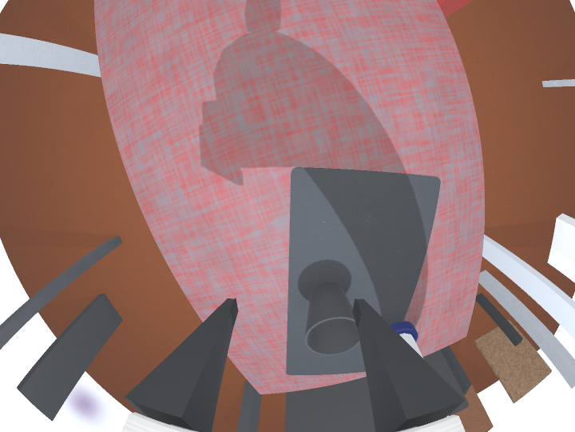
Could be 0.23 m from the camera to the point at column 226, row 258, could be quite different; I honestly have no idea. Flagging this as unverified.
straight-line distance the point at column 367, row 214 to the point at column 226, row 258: 0.21 m
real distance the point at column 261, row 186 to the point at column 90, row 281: 2.26 m
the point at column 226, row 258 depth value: 0.32 m
